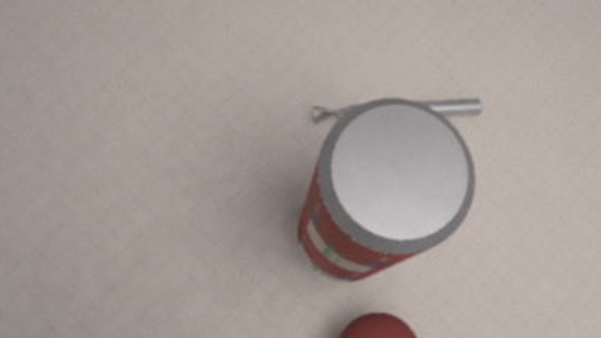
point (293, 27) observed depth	34 cm
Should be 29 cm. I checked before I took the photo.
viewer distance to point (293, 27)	29 cm
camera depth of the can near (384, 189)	15 cm
